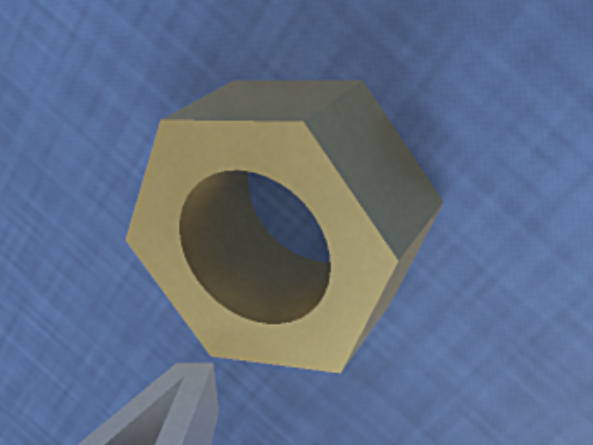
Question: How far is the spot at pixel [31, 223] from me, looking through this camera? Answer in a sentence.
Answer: In camera coordinates, the spot at pixel [31, 223] has a depth of 5.7 inches.

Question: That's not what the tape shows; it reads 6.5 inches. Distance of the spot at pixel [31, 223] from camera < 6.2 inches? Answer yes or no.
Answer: no

